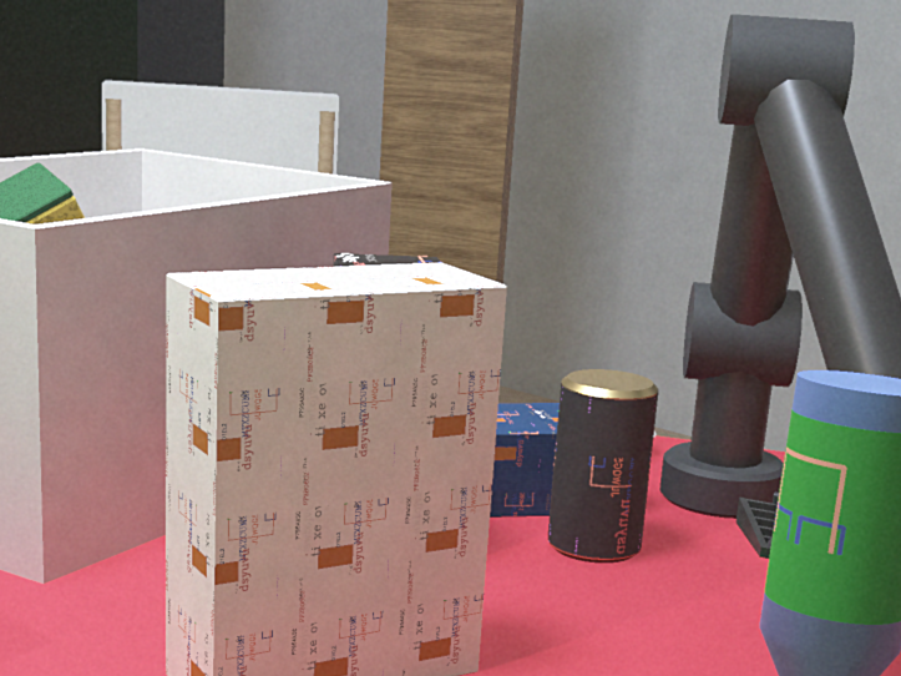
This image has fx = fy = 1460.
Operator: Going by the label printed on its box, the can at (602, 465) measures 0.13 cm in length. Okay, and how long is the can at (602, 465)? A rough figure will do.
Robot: Roughly 0.13 m. The 0.13 cm figure must have the wrong number or unit.
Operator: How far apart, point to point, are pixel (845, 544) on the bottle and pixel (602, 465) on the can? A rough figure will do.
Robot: 0.39 m
